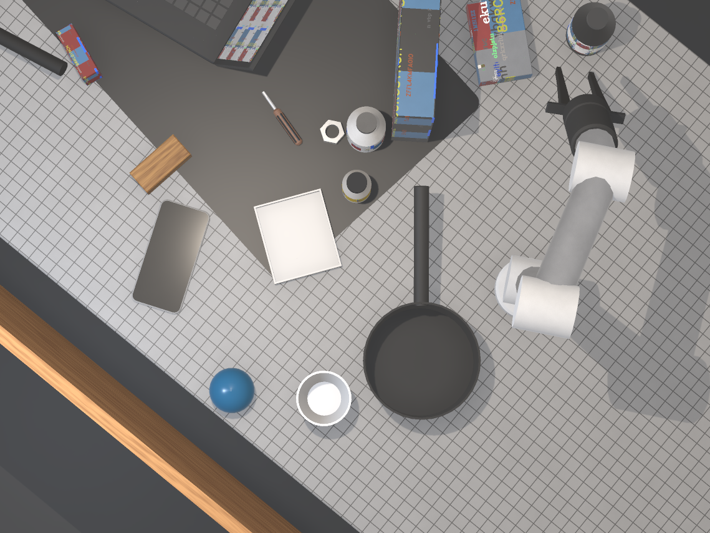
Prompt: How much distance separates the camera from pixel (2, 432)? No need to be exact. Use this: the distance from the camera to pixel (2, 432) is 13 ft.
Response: 13 ft

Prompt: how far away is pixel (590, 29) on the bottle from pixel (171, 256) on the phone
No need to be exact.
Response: 2 ft

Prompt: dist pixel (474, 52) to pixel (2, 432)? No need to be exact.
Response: 4 ft

